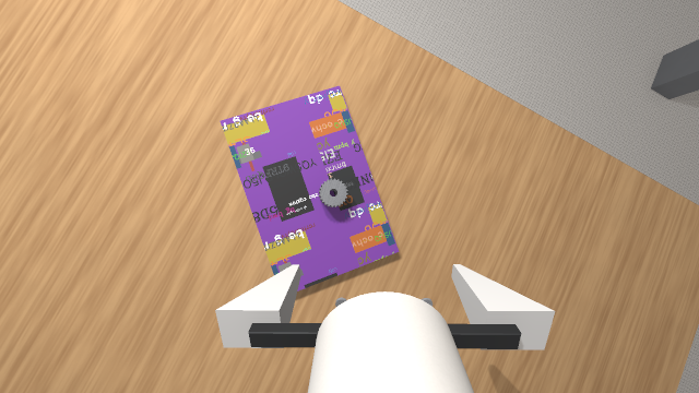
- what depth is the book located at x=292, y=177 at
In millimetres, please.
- about 282 millimetres
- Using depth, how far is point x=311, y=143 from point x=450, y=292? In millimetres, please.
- about 211 millimetres
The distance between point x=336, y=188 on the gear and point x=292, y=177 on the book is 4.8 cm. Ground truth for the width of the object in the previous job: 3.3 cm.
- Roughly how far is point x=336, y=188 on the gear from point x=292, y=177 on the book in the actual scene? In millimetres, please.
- 48 millimetres
